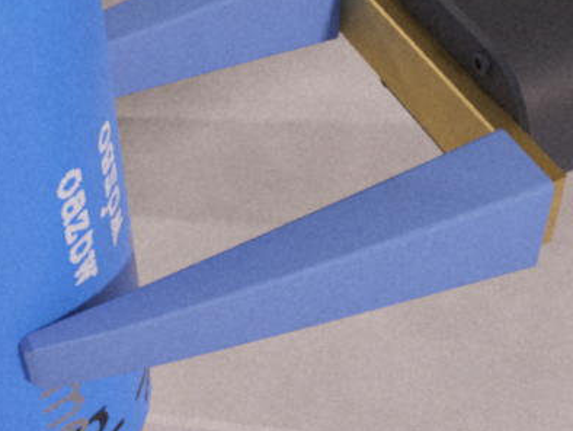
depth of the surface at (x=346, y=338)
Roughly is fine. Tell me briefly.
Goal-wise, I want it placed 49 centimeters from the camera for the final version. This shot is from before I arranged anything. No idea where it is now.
Relative to the camera, the surface at (x=346, y=338) sits at a depth of 38 centimeters.
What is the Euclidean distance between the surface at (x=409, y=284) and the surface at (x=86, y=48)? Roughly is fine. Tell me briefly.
The distance from the surface at (x=409, y=284) to the surface at (x=86, y=48) is 8 centimeters.
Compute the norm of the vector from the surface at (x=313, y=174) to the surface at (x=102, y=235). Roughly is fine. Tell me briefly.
From the surface at (x=313, y=174) to the surface at (x=102, y=235) it is 23 centimeters.
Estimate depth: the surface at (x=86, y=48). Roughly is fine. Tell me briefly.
The camera is separated from the surface at (x=86, y=48) by 18 centimeters.
